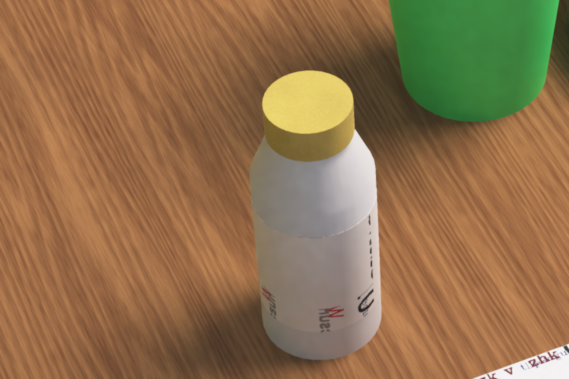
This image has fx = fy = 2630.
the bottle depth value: 87.4 centimetres
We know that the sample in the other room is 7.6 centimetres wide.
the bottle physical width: 4.2 centimetres
